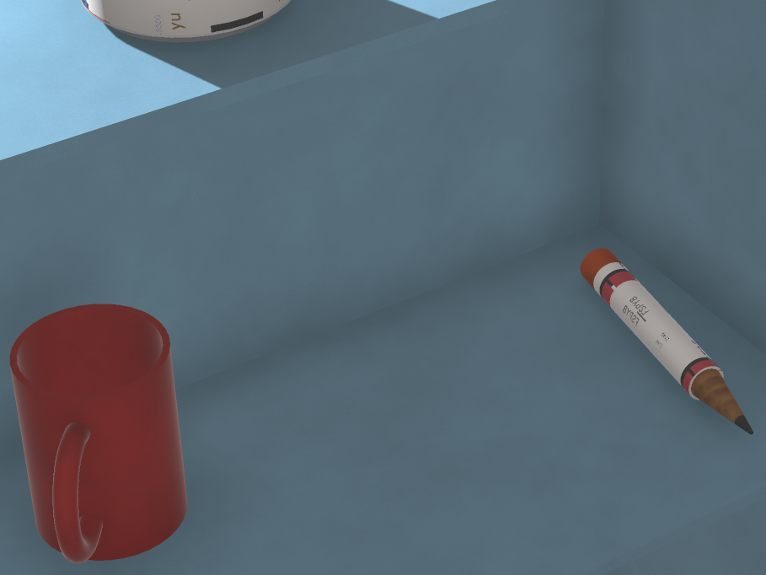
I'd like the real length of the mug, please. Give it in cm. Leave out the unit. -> 10.8
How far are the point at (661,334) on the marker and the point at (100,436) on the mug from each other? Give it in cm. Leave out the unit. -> 27.7
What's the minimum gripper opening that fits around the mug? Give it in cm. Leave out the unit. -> 6.3
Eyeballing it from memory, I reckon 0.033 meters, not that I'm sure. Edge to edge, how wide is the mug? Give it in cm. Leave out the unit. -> 6.3
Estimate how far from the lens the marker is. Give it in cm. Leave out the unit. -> 104.5
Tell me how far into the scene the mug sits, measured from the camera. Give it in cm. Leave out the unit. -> 90.3
